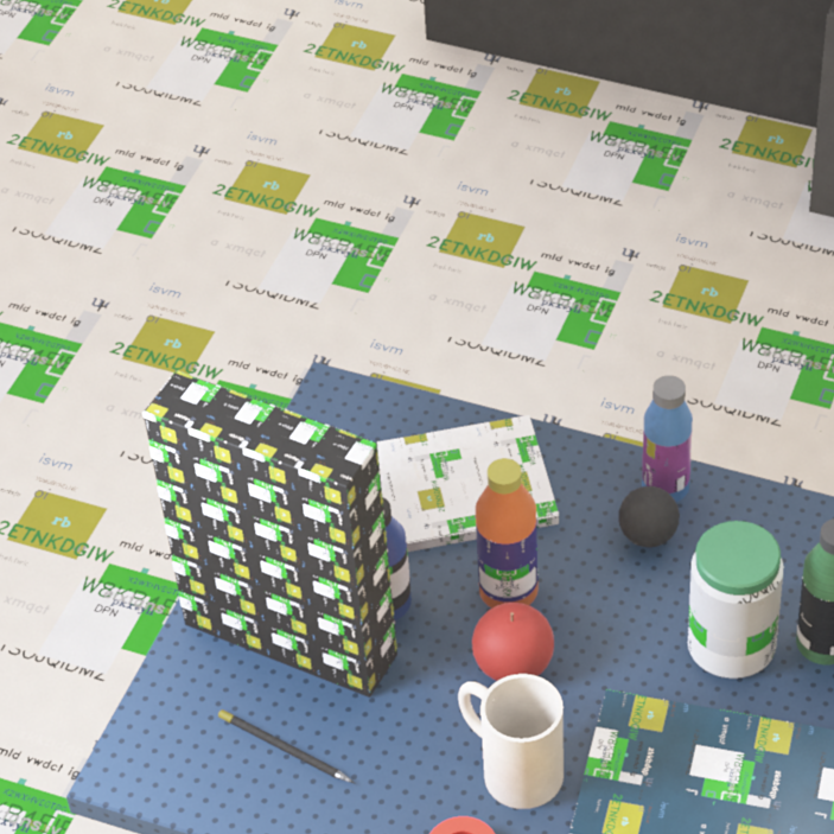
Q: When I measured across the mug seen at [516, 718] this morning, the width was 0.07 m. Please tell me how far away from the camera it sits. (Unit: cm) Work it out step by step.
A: Physical size ≈ 7.0 cm, as given
Endpoints: (483, 747), (562, 735)
Apparent size = sqrt((562 - 483)^2 + (747 - 735)^2) = 80 px
Focal length ≈ 2500 px
Distance from the camera = focal length * physical size / apparent size = 2500 * 7.0 / 80 = 218.8 cm
